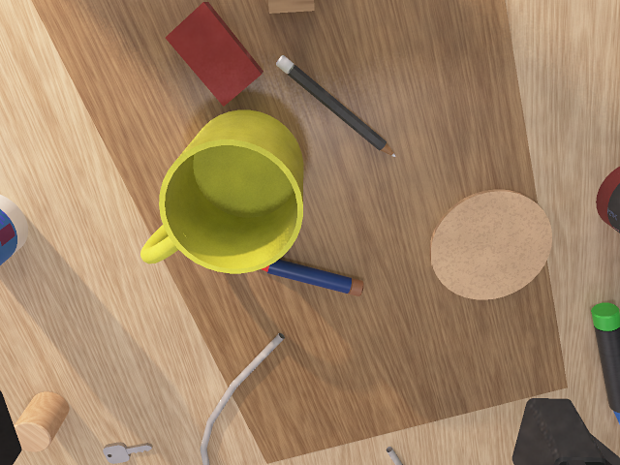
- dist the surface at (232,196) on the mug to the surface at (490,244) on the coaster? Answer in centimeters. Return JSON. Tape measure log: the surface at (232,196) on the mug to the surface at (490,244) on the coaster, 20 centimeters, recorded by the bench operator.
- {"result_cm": 20}
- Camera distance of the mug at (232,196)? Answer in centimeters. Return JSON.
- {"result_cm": 37.4}
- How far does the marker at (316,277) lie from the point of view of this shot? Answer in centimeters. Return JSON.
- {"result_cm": 39.4}
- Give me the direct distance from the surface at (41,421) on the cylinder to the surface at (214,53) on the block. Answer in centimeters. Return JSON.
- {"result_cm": 33.1}
